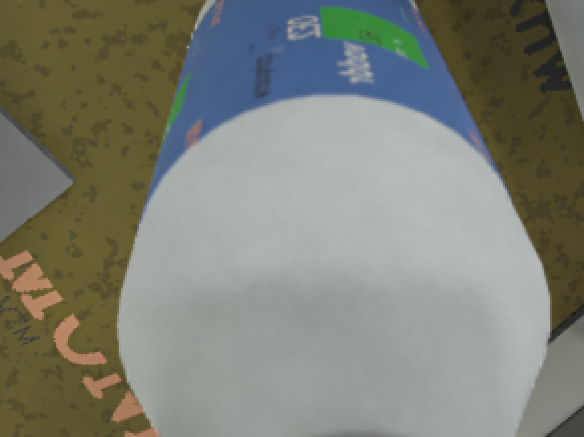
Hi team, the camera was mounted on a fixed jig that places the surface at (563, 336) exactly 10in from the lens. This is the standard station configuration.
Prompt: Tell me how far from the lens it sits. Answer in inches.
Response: 10in

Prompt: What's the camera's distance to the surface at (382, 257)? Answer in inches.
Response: 3.9in

